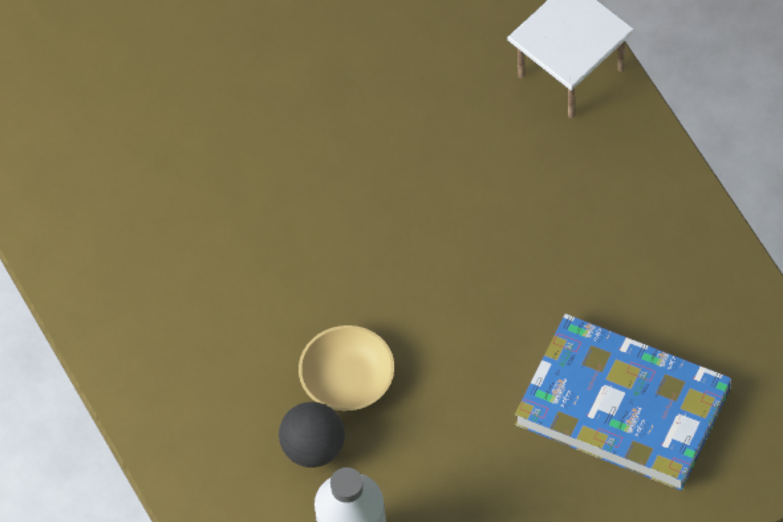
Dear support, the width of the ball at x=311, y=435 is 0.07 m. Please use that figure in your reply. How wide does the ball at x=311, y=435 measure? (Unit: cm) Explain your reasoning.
Physical span ≈ 7.0 cm (from the question)
There's nothing to calculate: the width is 7.0 cm.
